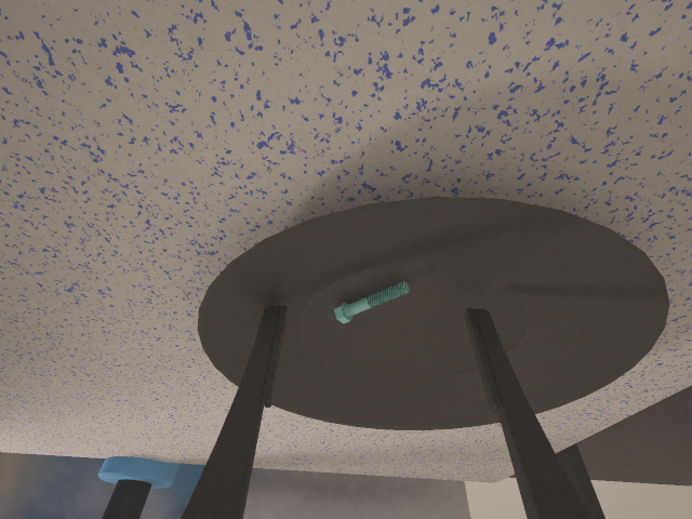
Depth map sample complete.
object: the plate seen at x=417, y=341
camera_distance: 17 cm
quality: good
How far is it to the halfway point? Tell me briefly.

It works out to 8.5 cm.

